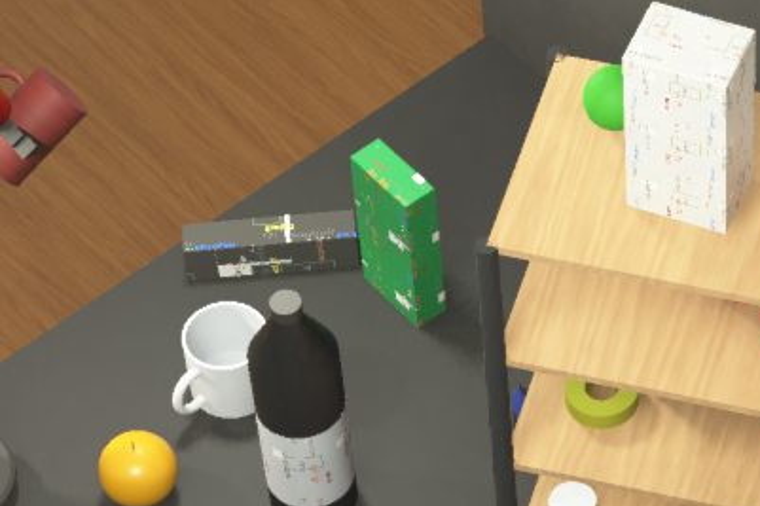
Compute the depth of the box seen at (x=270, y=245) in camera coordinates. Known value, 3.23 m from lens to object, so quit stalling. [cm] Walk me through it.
Depth = 323.0 cm (as stated)
Answer: 323.0 cm
